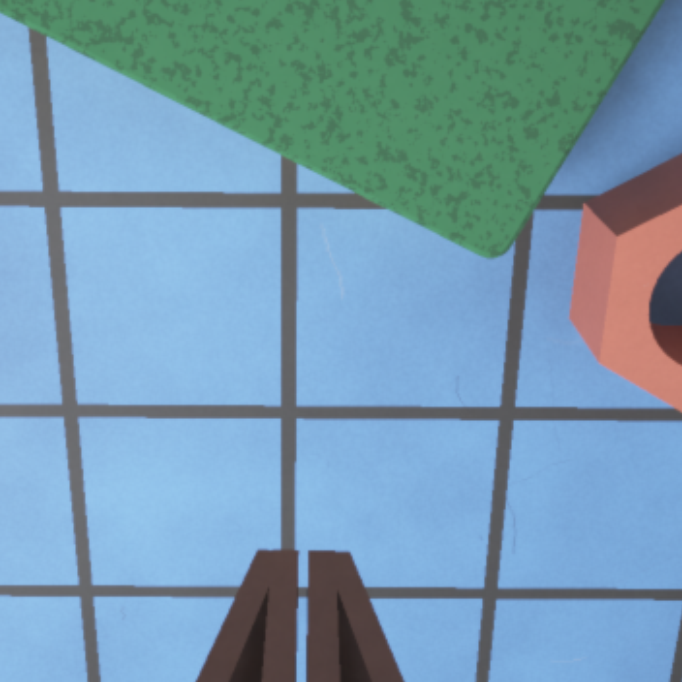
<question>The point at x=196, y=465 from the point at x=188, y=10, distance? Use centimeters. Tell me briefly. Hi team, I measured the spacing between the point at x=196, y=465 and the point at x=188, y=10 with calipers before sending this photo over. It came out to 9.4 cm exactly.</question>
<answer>I'll go with the given 9.4 cm.</answer>
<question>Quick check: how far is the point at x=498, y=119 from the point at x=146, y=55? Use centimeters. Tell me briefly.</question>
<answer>It comes to 5.2 cm.</answer>
